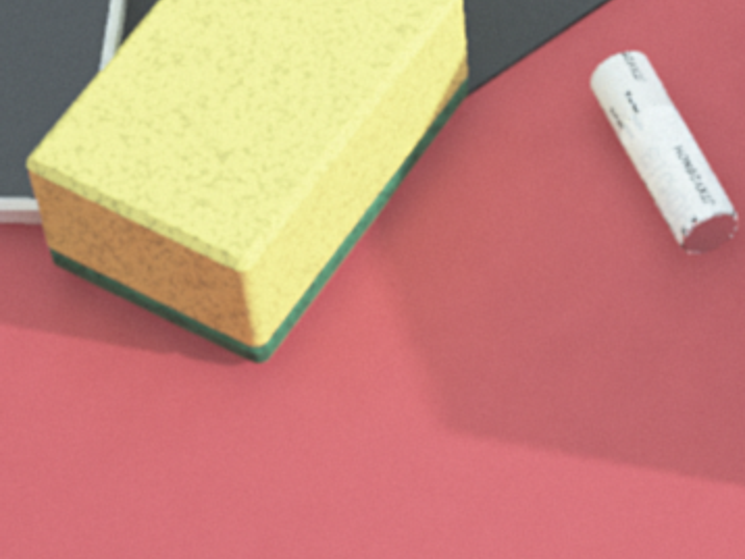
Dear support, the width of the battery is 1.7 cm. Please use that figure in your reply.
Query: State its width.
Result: 1.7 cm
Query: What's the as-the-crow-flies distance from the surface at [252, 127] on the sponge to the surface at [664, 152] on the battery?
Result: About 11.7 cm
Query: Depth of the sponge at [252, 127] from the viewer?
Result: About 90.8 cm
